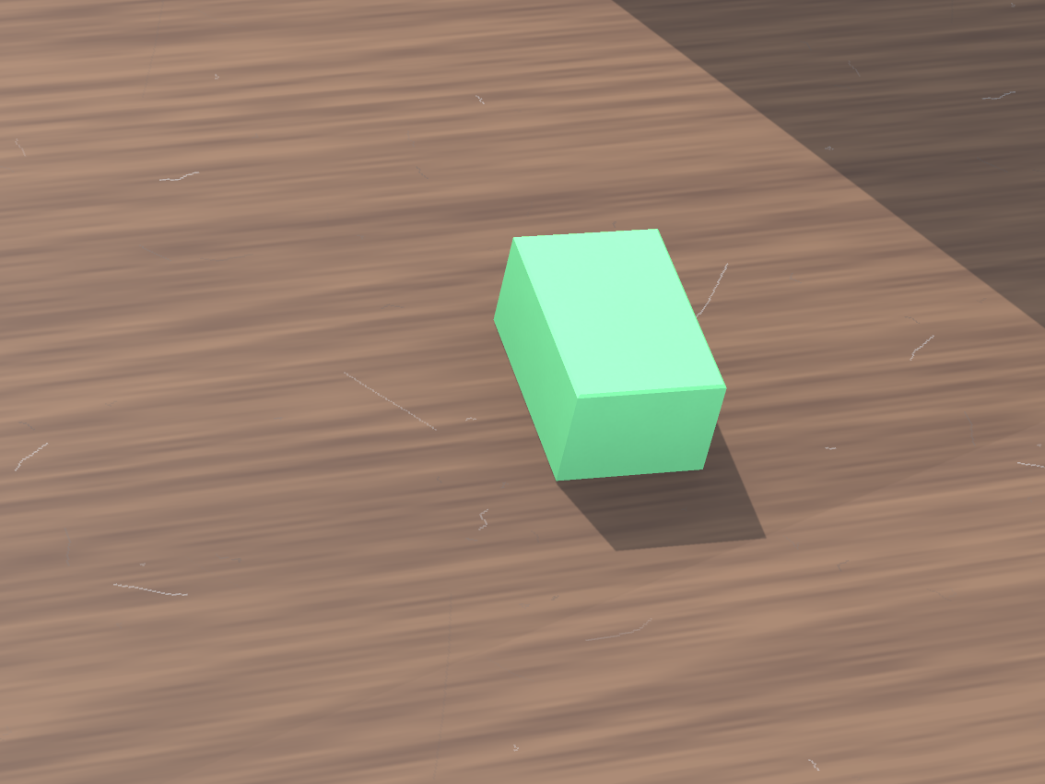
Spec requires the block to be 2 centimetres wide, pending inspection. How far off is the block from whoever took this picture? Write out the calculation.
Physical size ≈ 3.7 cm
Edge pixels: (519, 387), (696, 319)
Size in pixels = √((696 − 519)² + (387 − 319)²) = 190 px
Focal length ≈ 4370 px
Depth = focal length × physical size / size in pixels = 4370 × 3.7 / 190 = 85.1 cm
